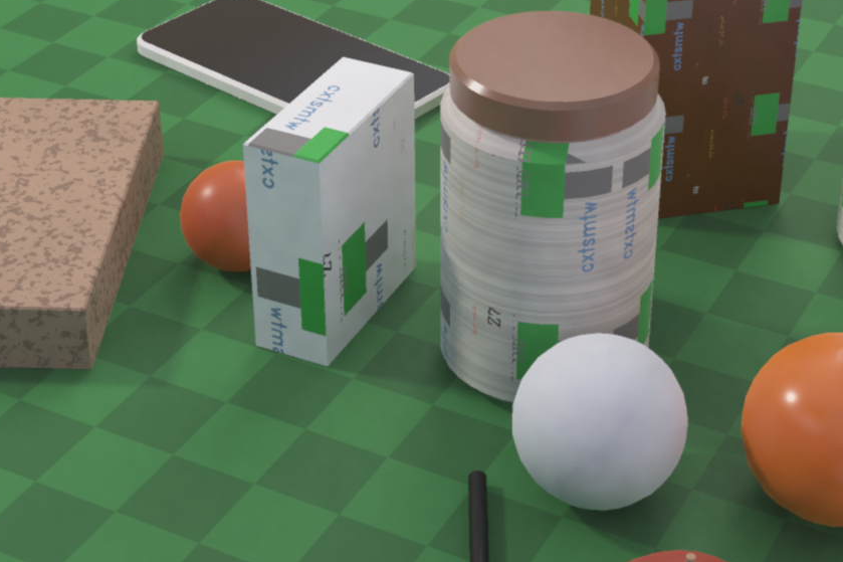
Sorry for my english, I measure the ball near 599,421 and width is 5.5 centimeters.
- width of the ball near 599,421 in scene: 5.5 centimeters
